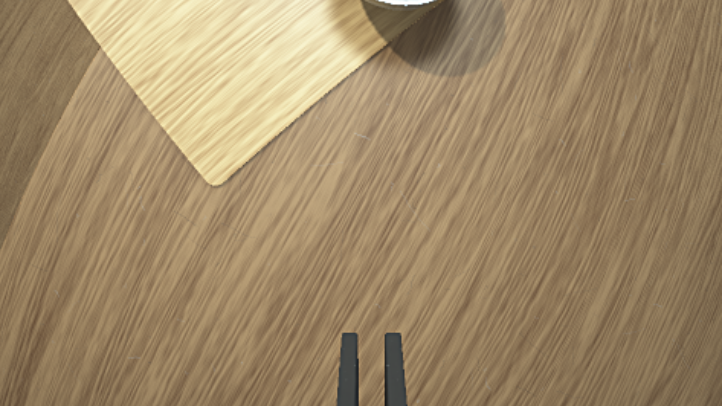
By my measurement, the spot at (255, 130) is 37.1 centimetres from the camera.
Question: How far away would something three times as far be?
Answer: That comes to 111.3 centimetres.

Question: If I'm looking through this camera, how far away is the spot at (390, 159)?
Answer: 38.1 centimetres.

